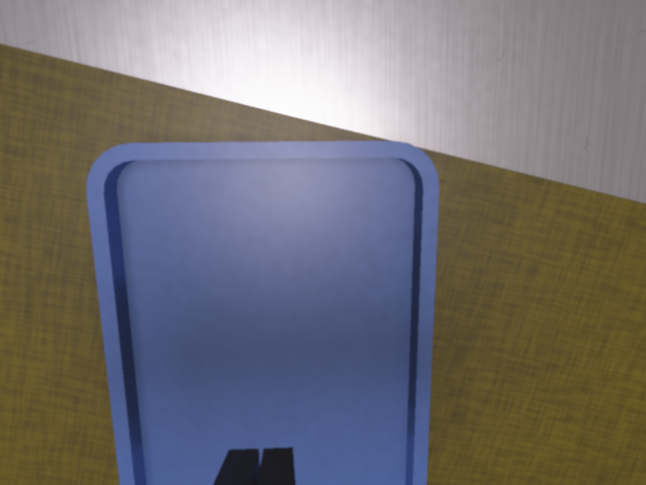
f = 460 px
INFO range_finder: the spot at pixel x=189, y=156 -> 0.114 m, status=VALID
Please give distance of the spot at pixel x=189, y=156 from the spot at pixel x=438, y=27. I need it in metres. approx. 0.074 m
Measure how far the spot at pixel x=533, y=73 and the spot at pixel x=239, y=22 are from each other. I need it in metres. approx. 0.08 m
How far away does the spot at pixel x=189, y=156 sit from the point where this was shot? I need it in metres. 0.114 m
